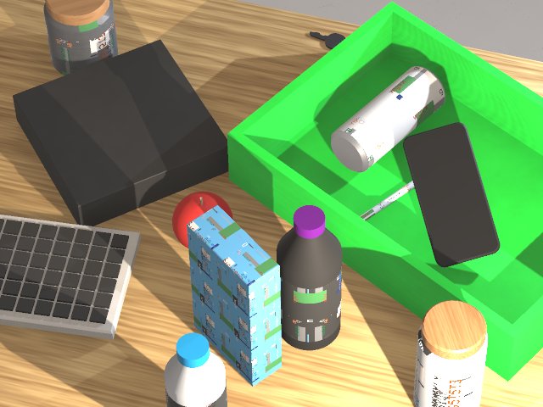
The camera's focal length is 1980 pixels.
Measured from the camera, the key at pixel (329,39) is 223cm away.
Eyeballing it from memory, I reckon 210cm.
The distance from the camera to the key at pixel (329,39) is 223cm.
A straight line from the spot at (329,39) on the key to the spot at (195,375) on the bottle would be 56cm long.
